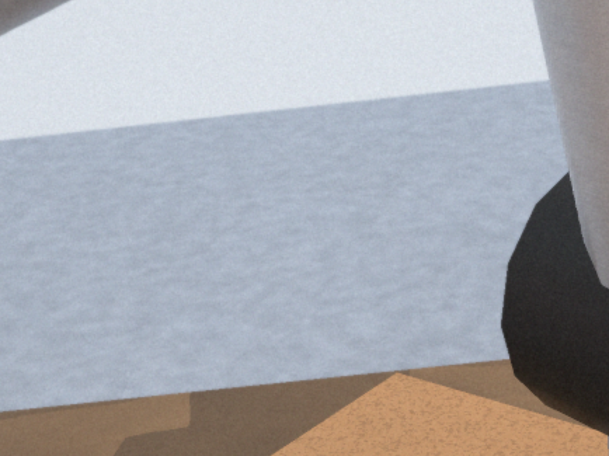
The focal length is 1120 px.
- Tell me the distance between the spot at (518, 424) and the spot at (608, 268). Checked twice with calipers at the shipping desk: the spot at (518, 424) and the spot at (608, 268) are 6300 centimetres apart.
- I think there's been a mix-up: it looks like 24.8 centimetres, not 6300 centimetres.
